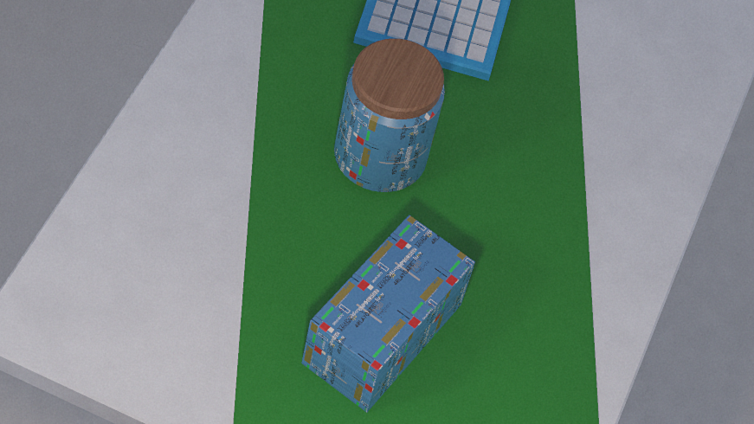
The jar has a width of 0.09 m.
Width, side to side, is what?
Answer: 0.09 m
